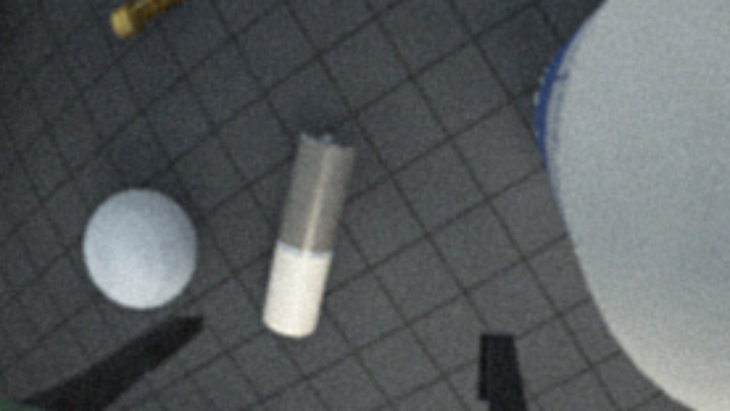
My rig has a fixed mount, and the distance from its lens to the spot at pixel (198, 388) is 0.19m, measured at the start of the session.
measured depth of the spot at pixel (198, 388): 0.19m
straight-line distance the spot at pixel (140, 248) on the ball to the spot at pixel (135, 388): 0.07m
